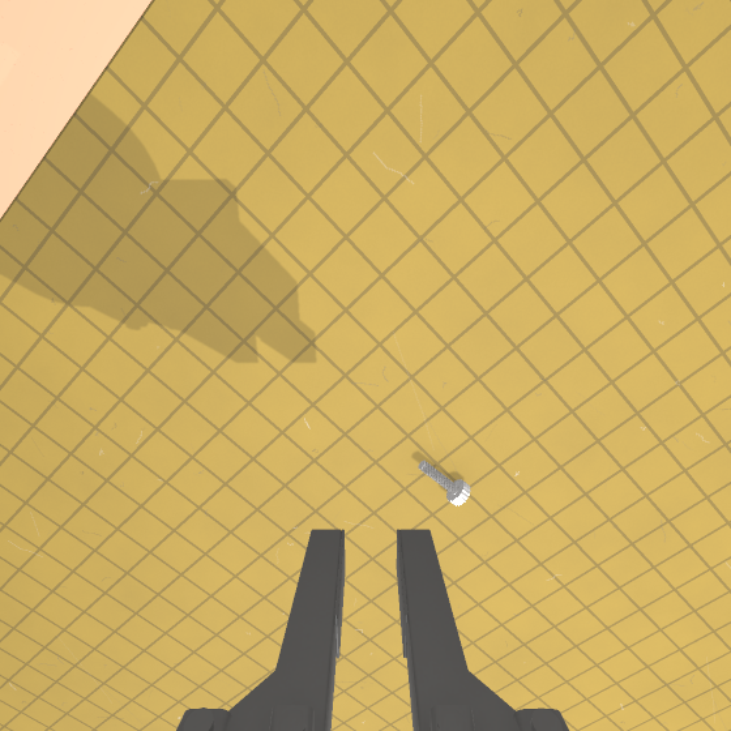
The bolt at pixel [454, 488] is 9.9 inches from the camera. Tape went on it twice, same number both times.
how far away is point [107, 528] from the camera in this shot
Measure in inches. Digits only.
11
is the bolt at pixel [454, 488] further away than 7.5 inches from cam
yes
